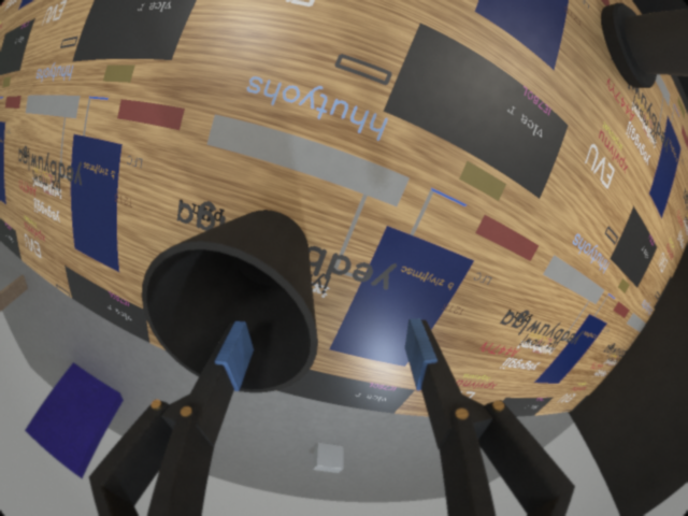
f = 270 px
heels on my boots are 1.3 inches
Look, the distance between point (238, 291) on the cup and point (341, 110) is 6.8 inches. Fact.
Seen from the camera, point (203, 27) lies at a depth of 5.5 inches.
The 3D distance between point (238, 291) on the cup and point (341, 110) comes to 6.8 inches.
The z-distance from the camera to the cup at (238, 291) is 8.6 inches.
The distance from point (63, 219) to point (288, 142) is 13 inches.
